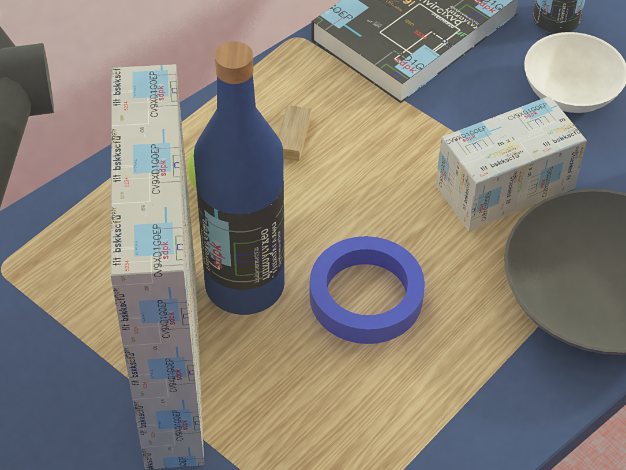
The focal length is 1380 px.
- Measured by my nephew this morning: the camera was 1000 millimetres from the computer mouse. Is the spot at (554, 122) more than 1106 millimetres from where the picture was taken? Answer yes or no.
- yes
